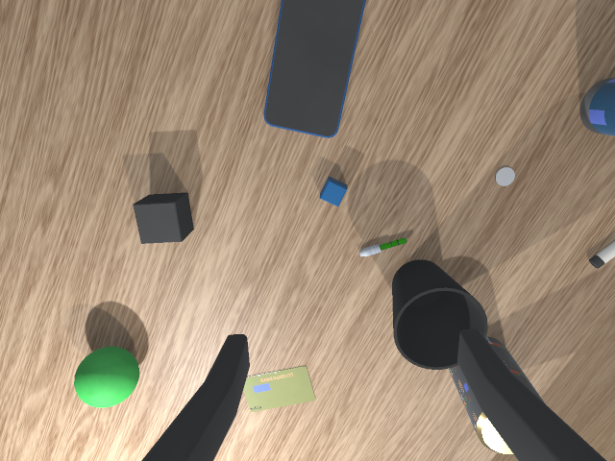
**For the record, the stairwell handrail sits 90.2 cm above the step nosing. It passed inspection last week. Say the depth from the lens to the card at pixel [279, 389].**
52.8 cm from the camera.

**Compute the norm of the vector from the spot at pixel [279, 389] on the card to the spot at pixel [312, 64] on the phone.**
It comes to 38.5 cm.

